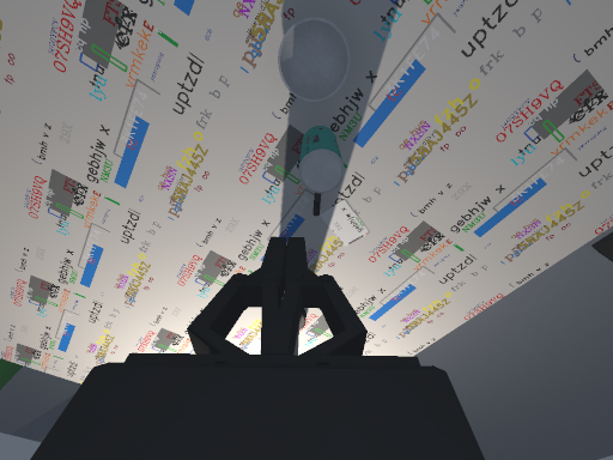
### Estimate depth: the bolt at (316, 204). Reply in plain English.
467 mm or so.

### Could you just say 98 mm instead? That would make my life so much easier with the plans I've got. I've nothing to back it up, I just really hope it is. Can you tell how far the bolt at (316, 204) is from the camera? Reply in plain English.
467 mm.

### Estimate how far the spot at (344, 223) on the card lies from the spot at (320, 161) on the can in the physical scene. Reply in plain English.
approx 213 mm

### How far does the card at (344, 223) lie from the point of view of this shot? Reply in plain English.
Roughly 501 mm.

